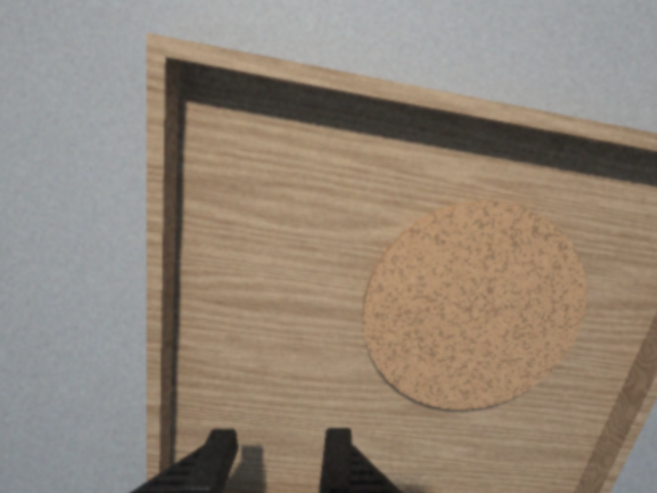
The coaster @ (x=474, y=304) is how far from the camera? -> Close to 16.1 centimetres.
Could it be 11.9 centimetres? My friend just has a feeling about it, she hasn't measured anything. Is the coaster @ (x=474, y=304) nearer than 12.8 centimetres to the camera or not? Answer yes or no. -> No
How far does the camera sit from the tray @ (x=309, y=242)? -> It's about 16 centimetres away.
